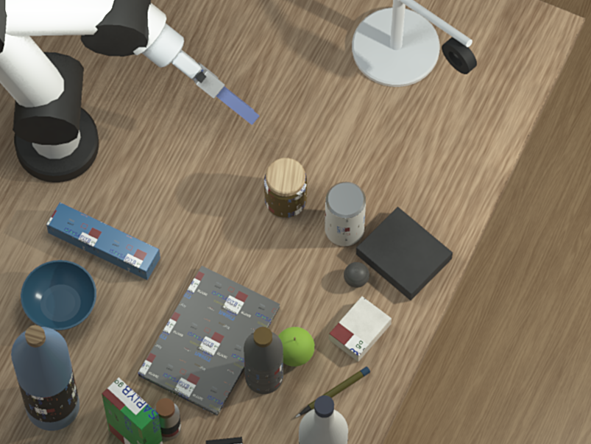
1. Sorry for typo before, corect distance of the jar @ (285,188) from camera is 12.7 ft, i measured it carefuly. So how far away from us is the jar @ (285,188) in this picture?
That's given as 12.7 ft.
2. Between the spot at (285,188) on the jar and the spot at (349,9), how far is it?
Straight line: 1.3 ft.
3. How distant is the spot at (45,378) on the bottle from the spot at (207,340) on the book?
I get 1.1 ft.
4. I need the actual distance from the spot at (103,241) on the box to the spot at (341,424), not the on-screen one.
It comes to 1.7 ft.
